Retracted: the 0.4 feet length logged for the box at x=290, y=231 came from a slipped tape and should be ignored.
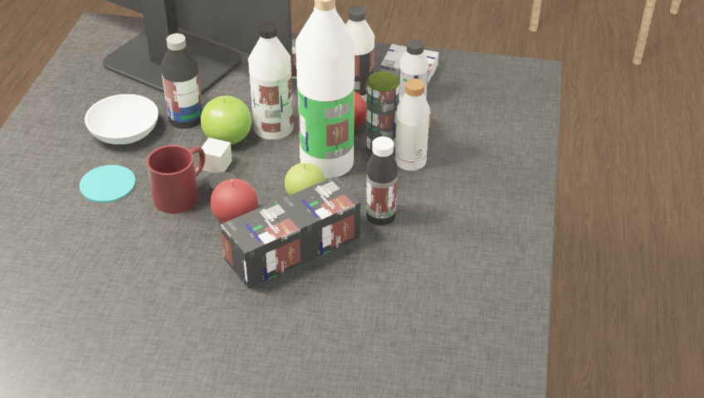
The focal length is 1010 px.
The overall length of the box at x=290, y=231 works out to 0.7 feet.
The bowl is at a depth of 5.7 feet.
